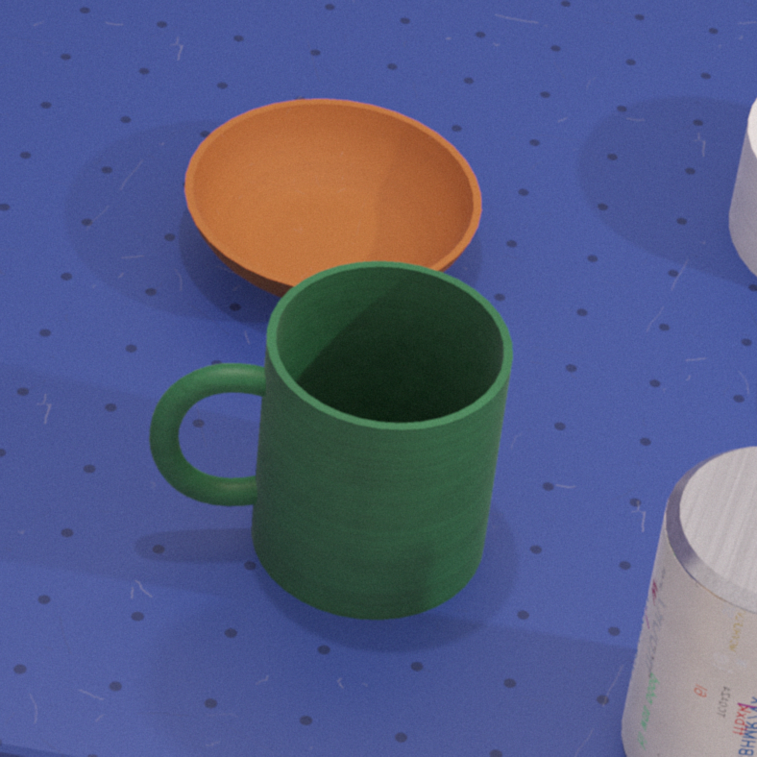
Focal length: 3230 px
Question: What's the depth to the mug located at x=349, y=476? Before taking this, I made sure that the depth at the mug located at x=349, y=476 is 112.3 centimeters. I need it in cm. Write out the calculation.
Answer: Distance from the camera ≈ 112.3 cm (given)
There's nothing to calculate: the depth is 112.3 cm.
